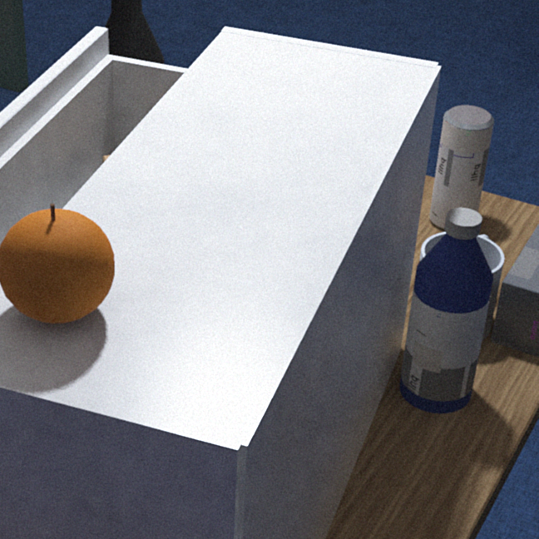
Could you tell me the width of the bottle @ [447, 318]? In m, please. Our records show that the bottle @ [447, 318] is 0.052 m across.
No need to estimate: it's 0.052 m.
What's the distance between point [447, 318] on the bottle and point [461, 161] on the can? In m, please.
I get 0.25 m.
